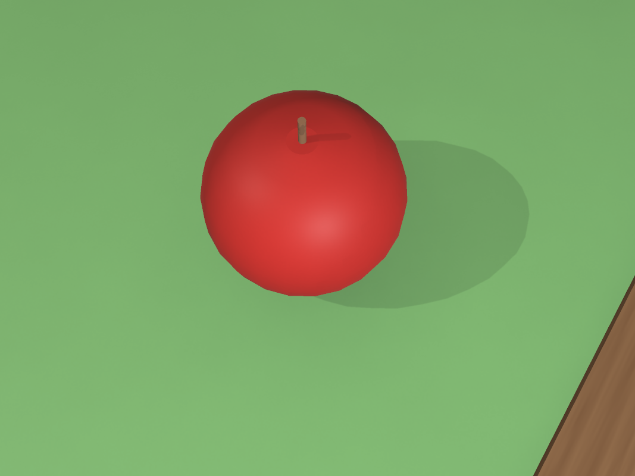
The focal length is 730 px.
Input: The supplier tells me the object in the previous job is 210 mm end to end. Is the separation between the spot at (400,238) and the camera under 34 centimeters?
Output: Yes
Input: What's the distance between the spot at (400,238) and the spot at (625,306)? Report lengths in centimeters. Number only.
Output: 8.2
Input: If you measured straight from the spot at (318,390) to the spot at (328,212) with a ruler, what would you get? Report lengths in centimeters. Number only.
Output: 6.9
